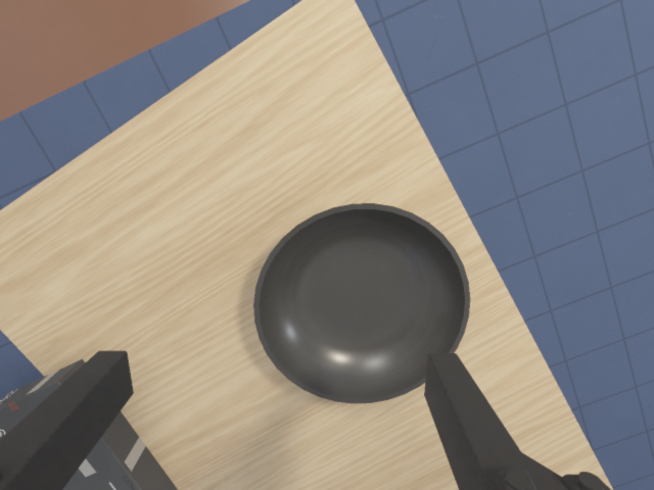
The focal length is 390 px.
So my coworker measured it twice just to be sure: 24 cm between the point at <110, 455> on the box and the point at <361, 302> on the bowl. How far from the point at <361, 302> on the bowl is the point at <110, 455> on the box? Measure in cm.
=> Straight line: 24 cm.
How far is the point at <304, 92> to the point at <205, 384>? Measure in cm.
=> Straight line: 25.6 cm.
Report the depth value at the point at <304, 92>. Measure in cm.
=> 28 cm.
